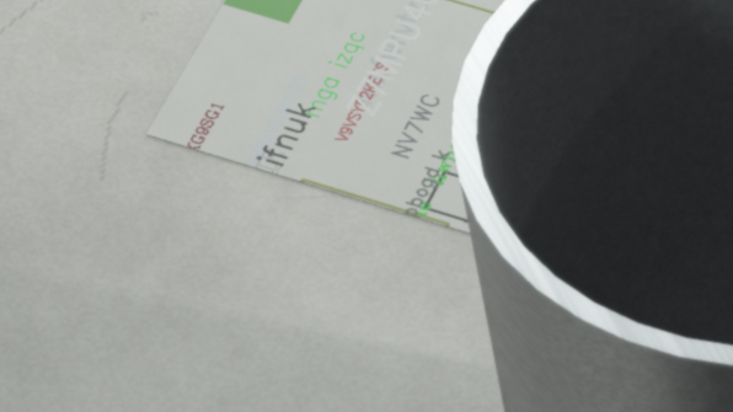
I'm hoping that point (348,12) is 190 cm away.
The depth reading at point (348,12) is 84 cm.
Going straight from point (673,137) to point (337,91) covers 10 cm.
